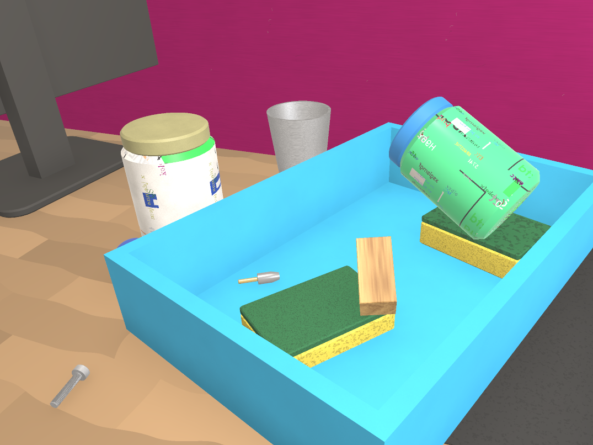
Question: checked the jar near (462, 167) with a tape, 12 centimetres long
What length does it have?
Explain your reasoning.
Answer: True size ≈ 12.0 cm (given)
No estimate is needed, so the answer is 12.0 cm.
